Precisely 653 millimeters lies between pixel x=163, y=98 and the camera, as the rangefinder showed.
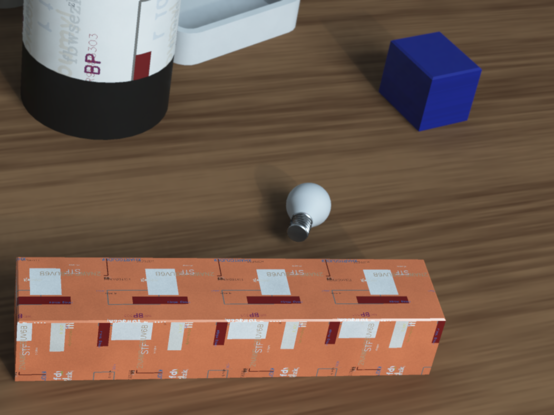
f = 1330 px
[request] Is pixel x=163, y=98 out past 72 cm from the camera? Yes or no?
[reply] no
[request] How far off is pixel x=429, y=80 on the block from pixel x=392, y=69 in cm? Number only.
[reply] 3.2
